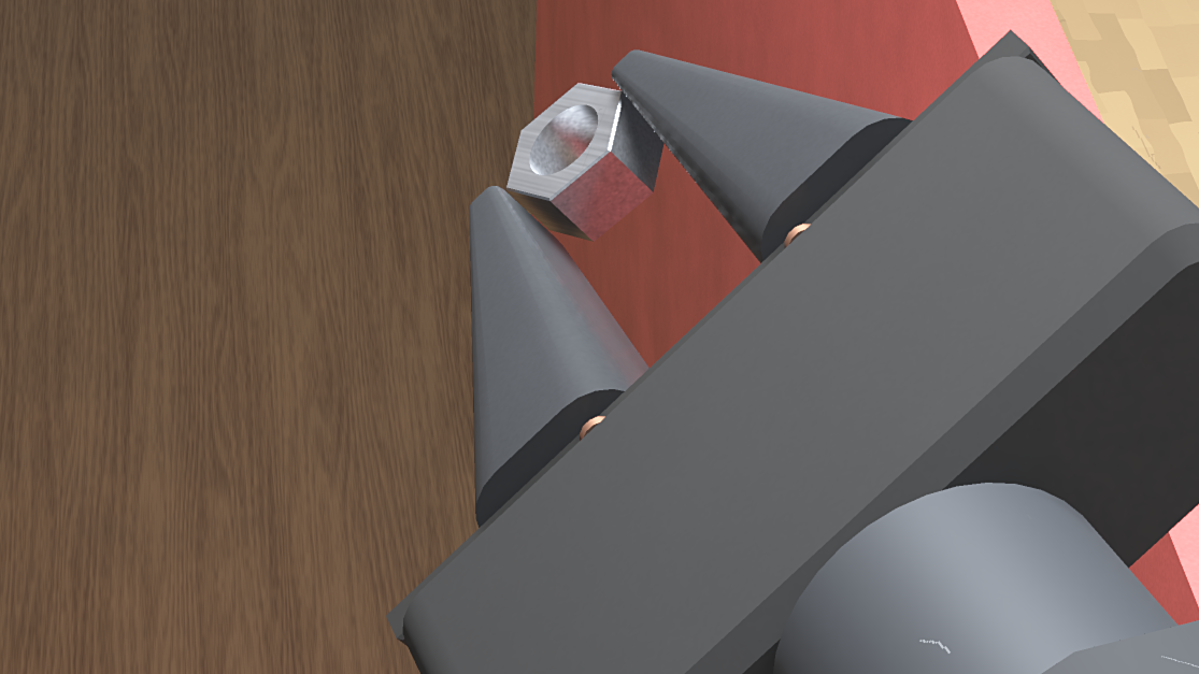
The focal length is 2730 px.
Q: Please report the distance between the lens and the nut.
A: 0.38 m.
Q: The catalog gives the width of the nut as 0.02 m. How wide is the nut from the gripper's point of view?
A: 0.02 m.
